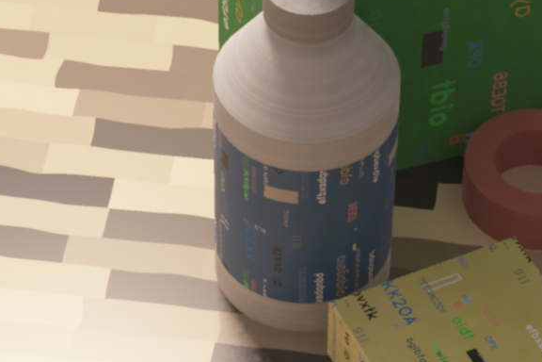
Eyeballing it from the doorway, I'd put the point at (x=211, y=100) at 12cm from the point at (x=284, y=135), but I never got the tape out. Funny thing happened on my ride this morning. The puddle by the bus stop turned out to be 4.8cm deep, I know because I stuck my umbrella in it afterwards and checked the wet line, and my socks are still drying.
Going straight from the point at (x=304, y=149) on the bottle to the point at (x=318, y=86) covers 2.2cm.
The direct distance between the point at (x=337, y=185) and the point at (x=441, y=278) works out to 5.9cm.
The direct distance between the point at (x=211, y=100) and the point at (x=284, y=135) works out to 15.1cm.
